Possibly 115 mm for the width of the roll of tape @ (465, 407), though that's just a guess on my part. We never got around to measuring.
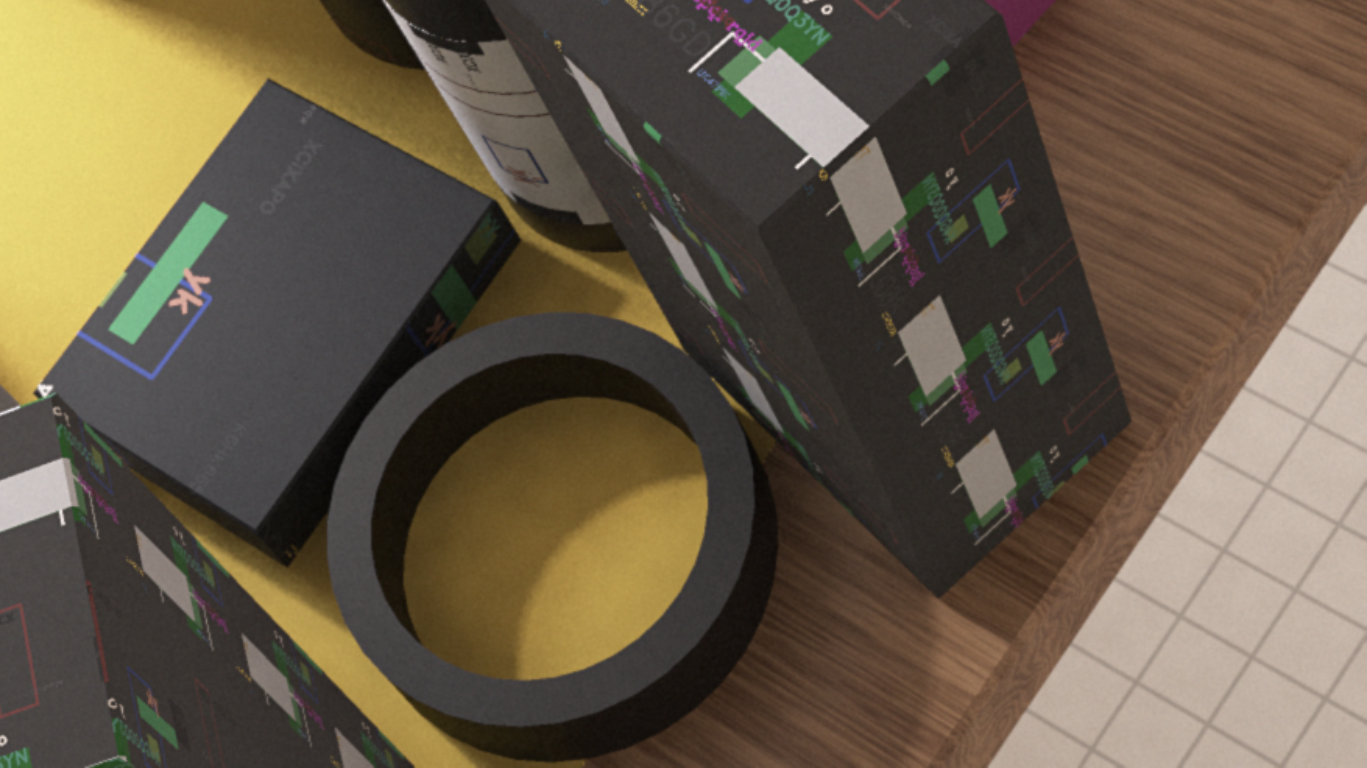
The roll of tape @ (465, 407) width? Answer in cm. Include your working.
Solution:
Distance ~ 72.9 cm
Edge pixels: (394, 684), (718, 387)
Size in pixels = sqrt((718 - 394)**2 + (684 - 387)**2) = 440 px
Focal length ~ 3380 px
Real size = distance * size in pixels / focal length = 72.9 * 440 / 3380 = 9.5 cm
